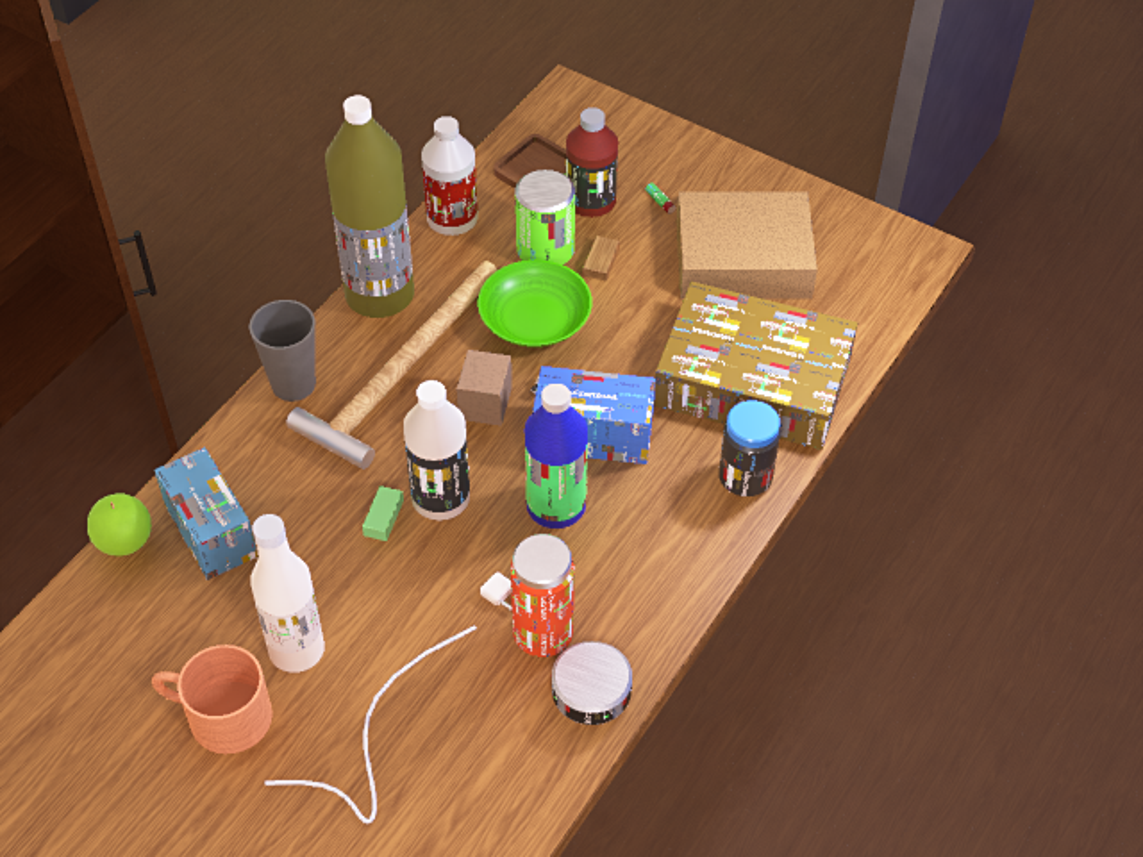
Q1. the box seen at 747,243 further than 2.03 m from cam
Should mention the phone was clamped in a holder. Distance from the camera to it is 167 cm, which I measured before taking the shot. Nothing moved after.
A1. no

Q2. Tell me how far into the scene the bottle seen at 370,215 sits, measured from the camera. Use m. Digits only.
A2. 1.56

